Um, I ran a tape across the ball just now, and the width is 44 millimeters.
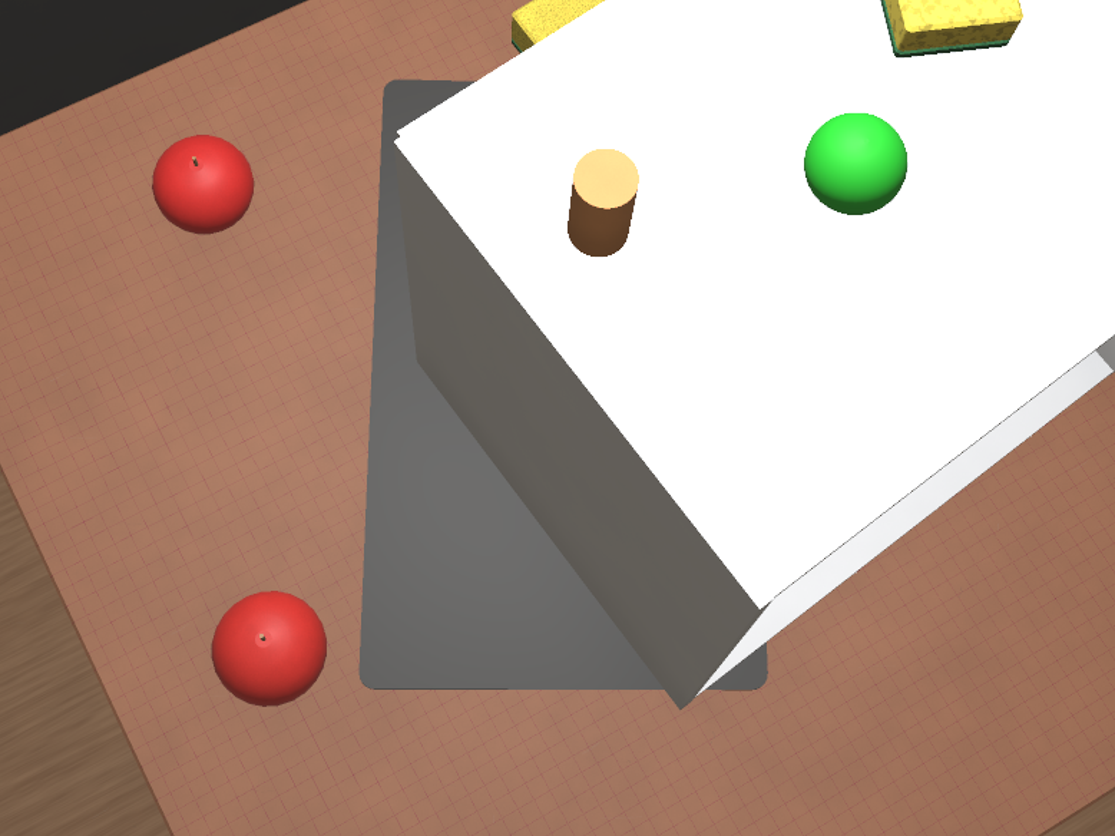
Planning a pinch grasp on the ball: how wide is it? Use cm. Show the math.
True size = 4.4 cm (as stated)
There's nothing to calculate: the width is 4.4 cm.
